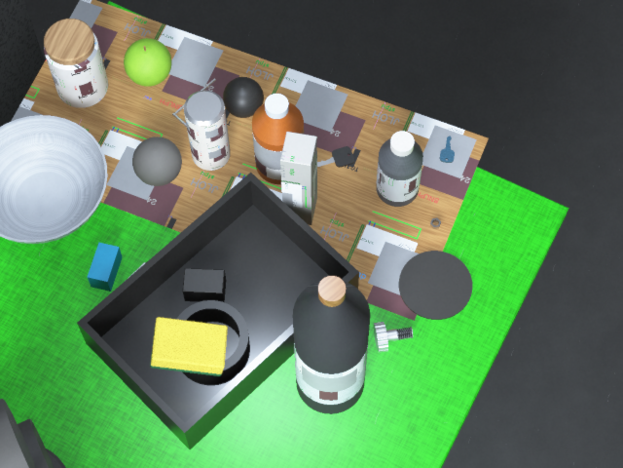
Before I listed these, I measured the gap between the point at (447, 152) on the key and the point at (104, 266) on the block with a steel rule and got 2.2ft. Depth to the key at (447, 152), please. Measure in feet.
8.7ft.
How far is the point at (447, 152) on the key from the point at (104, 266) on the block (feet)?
2.2ft.
